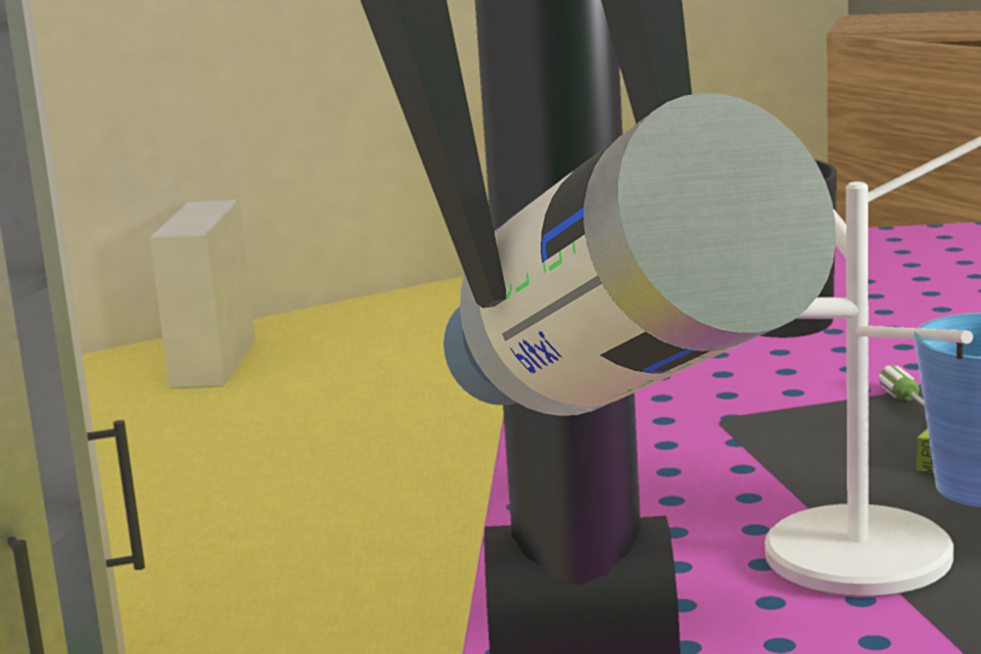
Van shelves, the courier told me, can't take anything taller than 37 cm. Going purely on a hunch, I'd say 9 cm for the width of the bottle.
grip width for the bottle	5 cm
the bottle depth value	32 cm
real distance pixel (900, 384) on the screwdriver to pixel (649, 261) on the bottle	108 cm
